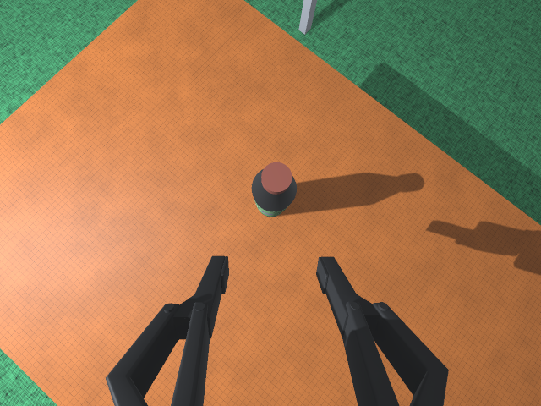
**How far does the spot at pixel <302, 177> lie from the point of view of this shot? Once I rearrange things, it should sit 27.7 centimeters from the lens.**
38.5 centimeters, roughly.

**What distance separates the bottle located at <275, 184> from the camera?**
19.7 centimeters from the camera.

